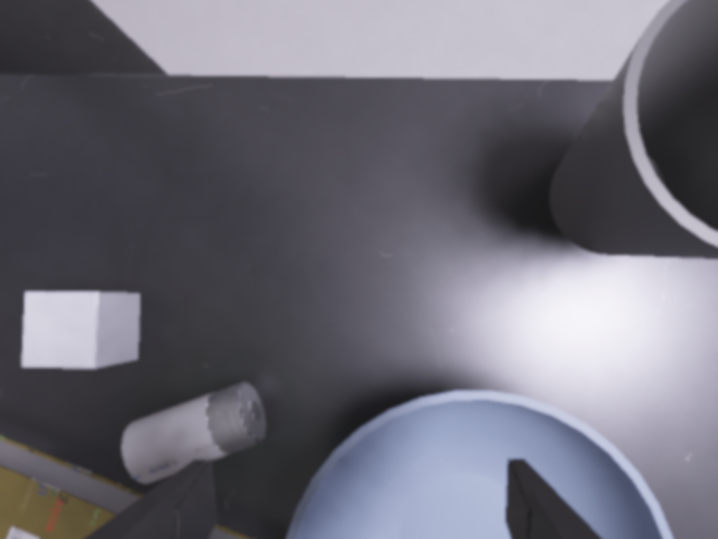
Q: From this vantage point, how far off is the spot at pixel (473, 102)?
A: 211 millimetres.
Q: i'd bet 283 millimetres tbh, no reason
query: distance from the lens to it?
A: It's roughly 211 millimetres from the lens.
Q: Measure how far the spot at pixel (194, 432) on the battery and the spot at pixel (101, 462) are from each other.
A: Somewhere around 64 millimetres.
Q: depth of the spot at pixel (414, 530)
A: Looks like 196 millimetres.
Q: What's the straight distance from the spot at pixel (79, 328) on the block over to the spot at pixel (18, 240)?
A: It comes to 71 millimetres.
